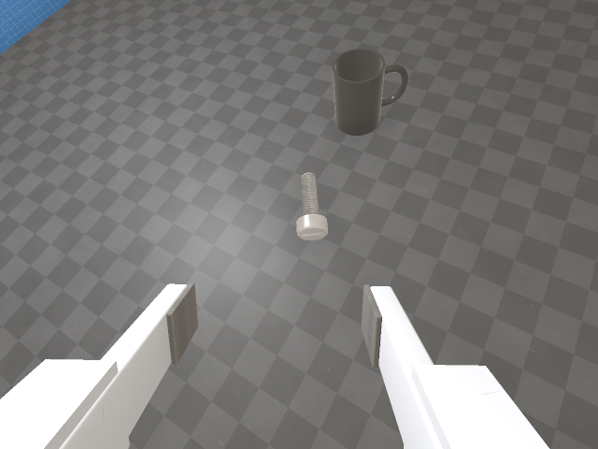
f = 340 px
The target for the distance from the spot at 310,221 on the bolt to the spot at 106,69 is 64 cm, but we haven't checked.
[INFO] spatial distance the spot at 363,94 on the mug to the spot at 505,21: 35 cm.
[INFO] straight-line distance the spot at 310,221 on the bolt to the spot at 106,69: 56 cm.
